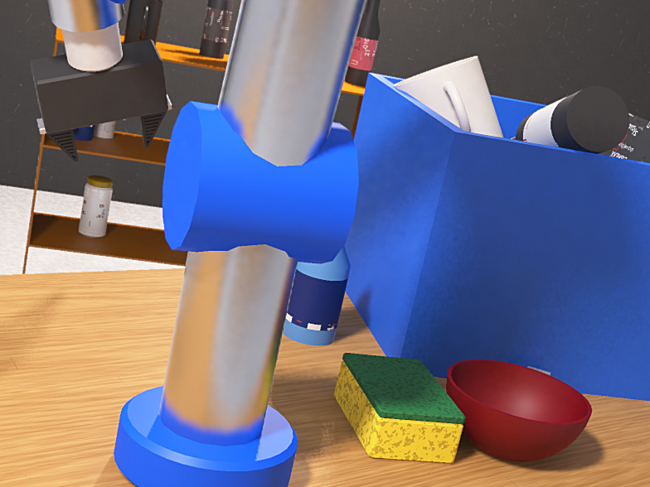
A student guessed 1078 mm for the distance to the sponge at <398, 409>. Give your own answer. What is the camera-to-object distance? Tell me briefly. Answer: About 804 mm from the camera.
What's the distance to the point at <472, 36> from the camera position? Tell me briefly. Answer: Looks like 4016 mm.
